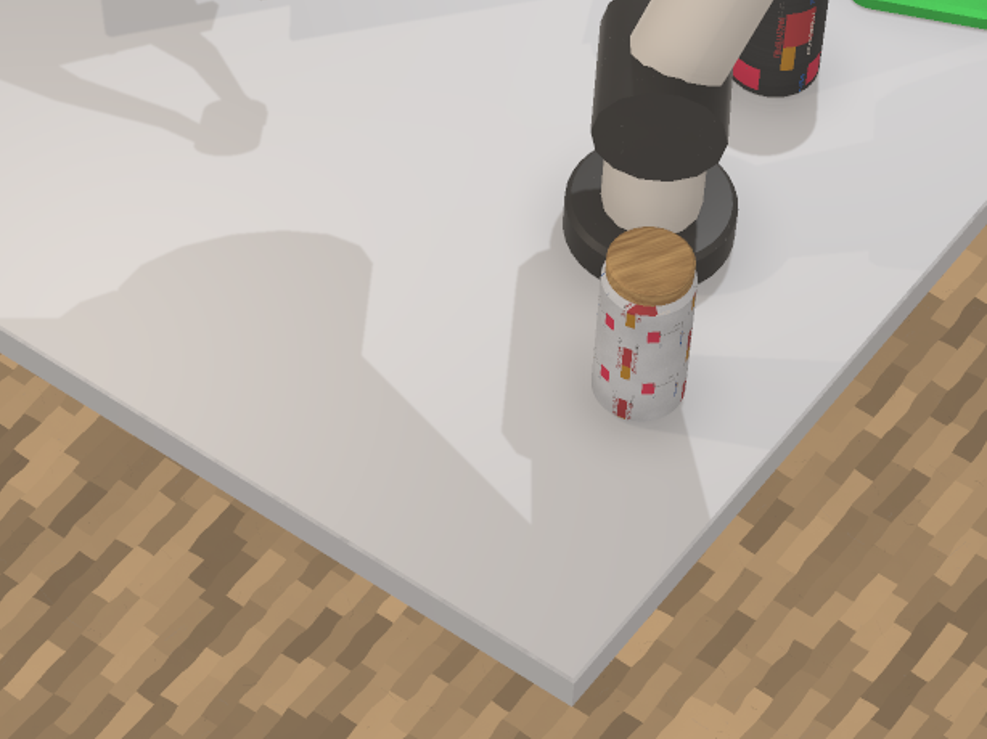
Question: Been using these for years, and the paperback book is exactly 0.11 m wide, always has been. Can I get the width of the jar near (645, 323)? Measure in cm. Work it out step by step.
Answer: Depth ≈ 326.0 cm
Edges: (596, 319), (691, 328)
Size in the image = √((691 - 596)² + (328 - 319)²) = 95 px
Focal length ≈ 5020 px
Actual size = depth · size in the image / focal length = 326.0 · 95 / 5020 = 6.2 cm
